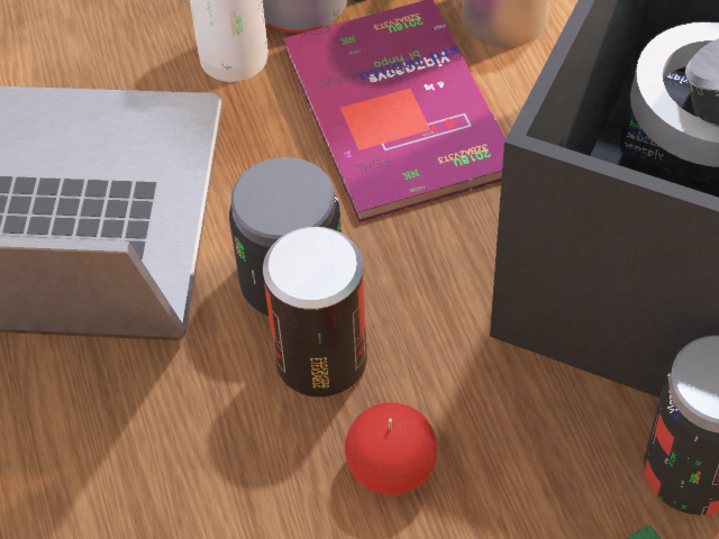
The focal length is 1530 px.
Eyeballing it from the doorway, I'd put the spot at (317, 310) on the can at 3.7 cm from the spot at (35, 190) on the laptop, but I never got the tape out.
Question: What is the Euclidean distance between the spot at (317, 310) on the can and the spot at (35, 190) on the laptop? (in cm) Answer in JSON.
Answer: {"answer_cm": 31.1}

